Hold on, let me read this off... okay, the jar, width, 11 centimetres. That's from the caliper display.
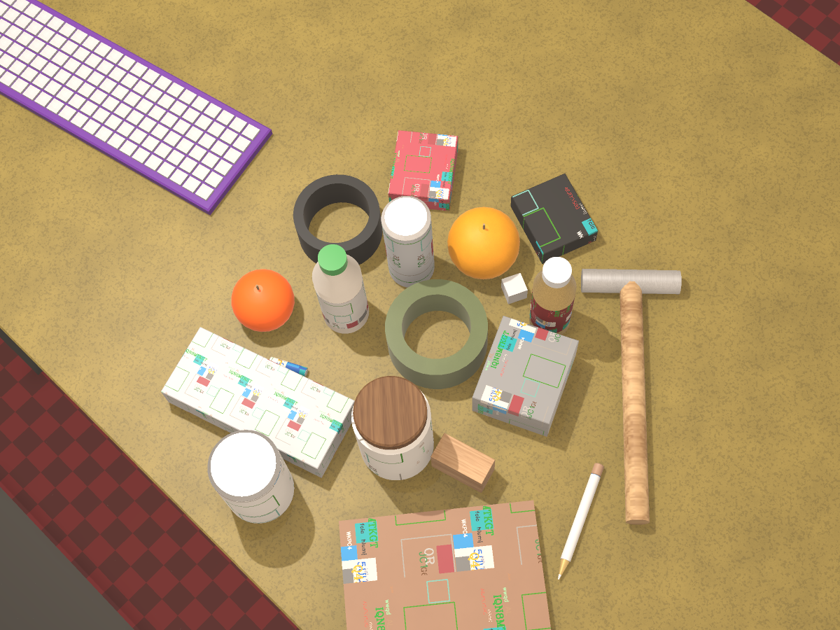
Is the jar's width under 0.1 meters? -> No
